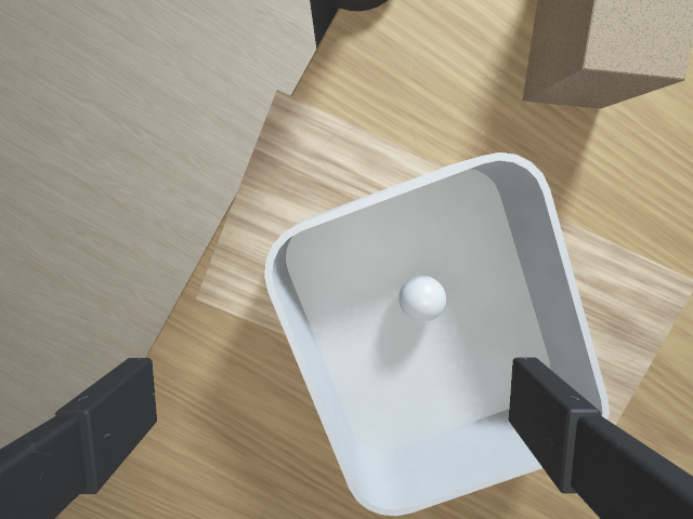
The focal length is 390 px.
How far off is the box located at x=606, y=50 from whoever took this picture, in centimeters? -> 26 cm
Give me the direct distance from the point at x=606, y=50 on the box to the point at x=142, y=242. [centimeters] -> 135.1 cm
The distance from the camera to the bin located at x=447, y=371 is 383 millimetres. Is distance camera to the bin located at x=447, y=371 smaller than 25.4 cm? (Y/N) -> N
